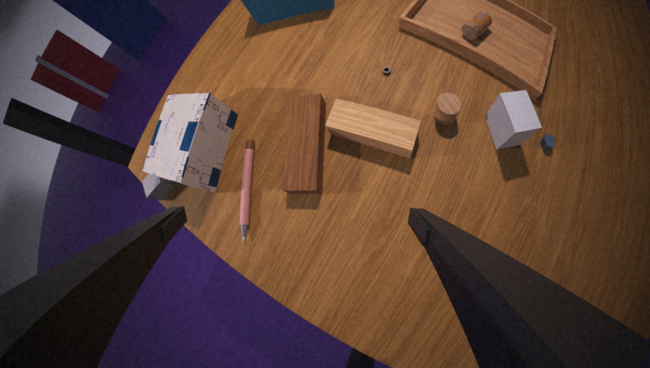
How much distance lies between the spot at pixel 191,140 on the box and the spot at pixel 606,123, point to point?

59.4cm.

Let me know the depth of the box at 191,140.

27.8cm.

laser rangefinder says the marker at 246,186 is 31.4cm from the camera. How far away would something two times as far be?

62.8cm.

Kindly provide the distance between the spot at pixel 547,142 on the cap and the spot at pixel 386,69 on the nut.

23cm.

